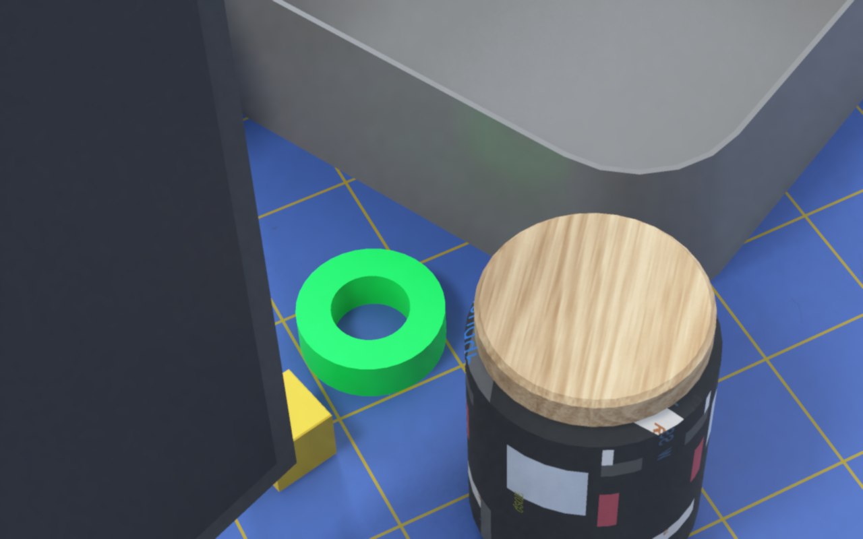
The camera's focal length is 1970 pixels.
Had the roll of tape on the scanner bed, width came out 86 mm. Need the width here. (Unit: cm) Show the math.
Real size ≈ 8.6 cm (your figure)
Answer: 8.6 cm
